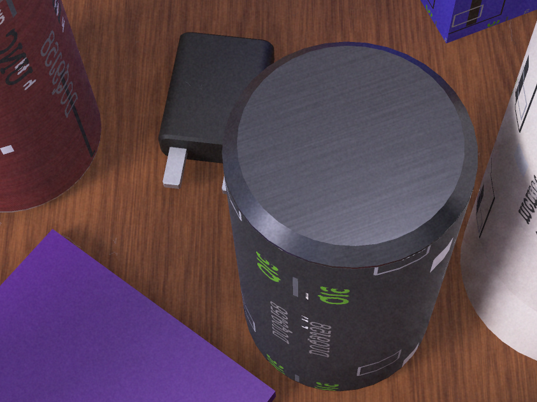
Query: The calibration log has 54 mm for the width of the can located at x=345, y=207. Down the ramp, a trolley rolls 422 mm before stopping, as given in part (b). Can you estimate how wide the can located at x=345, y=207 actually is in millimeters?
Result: 54 mm.
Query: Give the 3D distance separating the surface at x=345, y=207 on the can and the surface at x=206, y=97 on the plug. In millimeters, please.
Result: About 126 mm.
